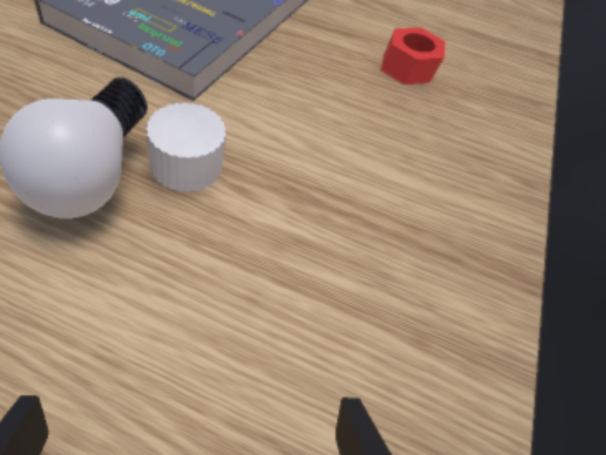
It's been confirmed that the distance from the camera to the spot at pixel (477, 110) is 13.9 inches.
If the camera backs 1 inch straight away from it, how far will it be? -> 14.9 inches
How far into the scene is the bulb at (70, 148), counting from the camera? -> 6.8 inches
